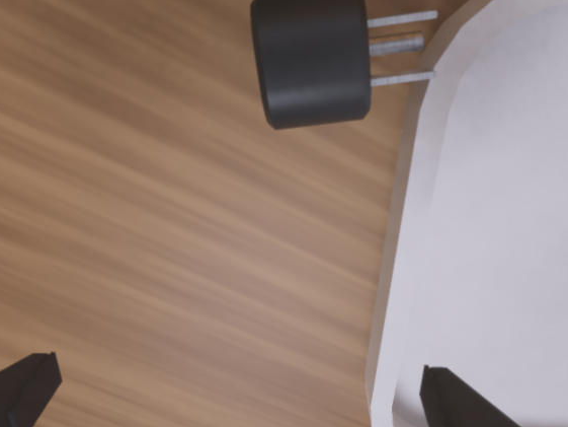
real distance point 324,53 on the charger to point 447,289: 3.6 inches
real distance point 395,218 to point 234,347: 3.1 inches
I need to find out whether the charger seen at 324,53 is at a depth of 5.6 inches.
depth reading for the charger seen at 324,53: 3.9 inches
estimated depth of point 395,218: 5.4 inches
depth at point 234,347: 6.7 inches
